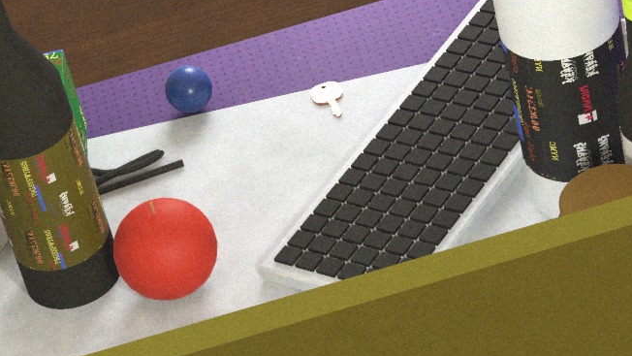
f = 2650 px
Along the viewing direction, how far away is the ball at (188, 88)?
7.1 ft.
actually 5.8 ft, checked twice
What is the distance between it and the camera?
5.8 ft.
